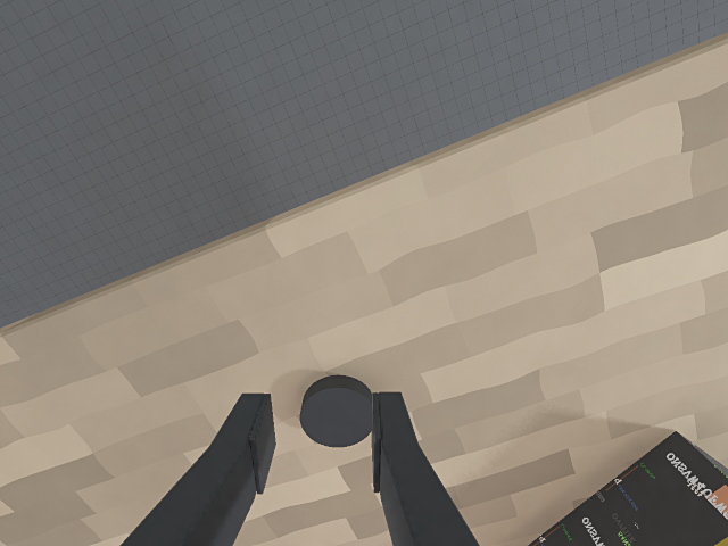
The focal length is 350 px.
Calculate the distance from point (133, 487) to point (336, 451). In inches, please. 5.8 in
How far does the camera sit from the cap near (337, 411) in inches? 8.5 in
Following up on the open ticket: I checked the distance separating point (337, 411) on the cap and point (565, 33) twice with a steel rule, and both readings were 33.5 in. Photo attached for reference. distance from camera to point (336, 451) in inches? 9.6 in
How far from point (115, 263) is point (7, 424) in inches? 28.5 in
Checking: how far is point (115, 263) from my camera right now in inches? 33.2 in
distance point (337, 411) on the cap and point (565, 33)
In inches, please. 33.5 in
